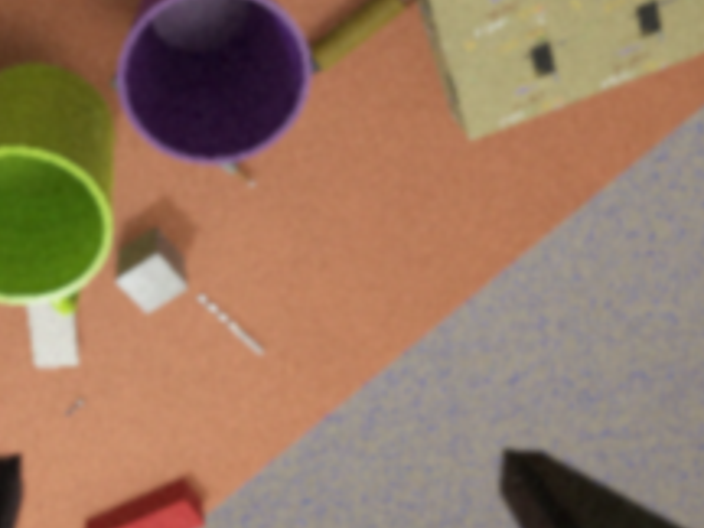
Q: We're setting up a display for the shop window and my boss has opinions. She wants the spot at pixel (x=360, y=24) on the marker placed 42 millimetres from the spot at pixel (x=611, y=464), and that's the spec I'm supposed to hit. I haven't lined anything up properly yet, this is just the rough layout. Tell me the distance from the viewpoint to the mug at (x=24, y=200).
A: 502 millimetres.
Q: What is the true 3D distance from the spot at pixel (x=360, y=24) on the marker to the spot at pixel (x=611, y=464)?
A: 1533 millimetres.
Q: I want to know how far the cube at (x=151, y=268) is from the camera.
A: 524 millimetres.
